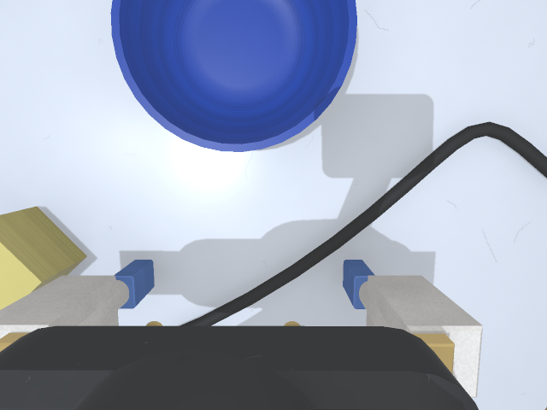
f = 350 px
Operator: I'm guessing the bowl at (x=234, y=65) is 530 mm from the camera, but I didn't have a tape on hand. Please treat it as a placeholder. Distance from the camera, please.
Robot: 148 mm
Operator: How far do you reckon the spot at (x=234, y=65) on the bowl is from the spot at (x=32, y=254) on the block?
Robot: 113 mm
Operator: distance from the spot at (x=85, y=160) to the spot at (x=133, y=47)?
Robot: 57 mm
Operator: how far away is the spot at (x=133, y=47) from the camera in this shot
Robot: 134 mm
